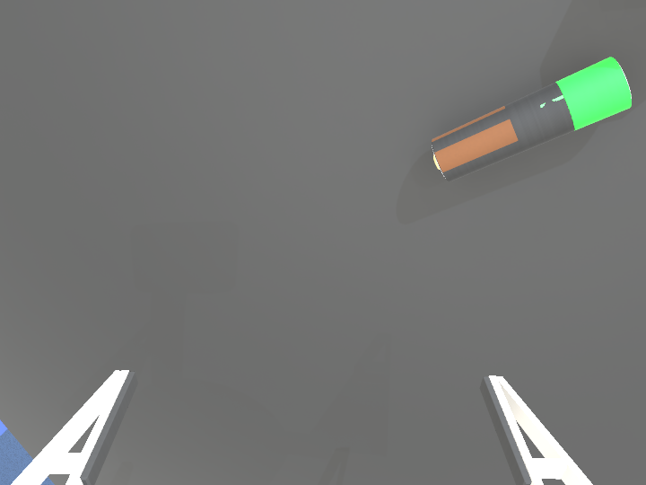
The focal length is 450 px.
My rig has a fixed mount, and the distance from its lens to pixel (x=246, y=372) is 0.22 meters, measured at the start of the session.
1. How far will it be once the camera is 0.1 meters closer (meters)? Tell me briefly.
It works out to 0.12 meters.
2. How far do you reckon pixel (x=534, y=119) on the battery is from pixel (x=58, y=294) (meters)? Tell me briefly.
Straight line: 0.227 meters.
